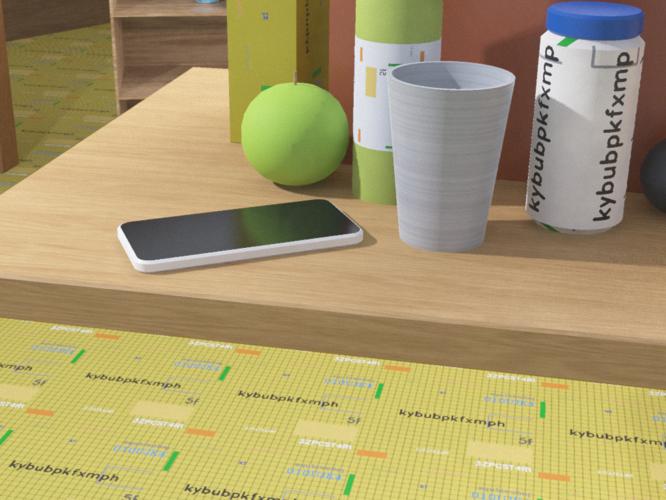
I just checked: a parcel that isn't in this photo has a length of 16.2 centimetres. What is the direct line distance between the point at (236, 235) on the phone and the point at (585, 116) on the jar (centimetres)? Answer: Roughly 23.3 centimetres
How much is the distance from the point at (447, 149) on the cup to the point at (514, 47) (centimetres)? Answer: Roughly 16.8 centimetres
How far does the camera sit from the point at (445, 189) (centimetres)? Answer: Roughly 63.5 centimetres
